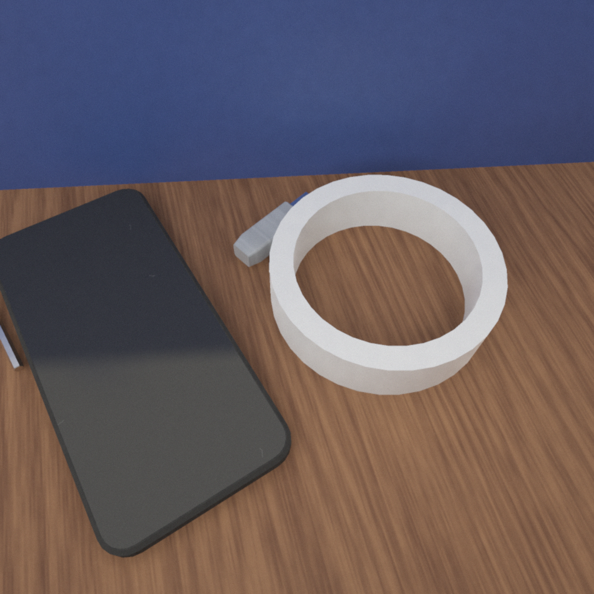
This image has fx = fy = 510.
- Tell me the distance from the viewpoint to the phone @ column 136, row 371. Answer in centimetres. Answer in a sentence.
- The z-distance from the camera to the phone @ column 136, row 371 is 19.7 cm.
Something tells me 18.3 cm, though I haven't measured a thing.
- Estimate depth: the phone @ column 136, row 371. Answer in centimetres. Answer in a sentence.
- In camera coordinates, the phone @ column 136, row 371 has a depth of 19.7 cm.
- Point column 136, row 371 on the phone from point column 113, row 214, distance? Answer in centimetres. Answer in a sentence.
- The vector from point column 136, row 371 on the phone to point column 113, row 214 has a length of 8.2 cm.
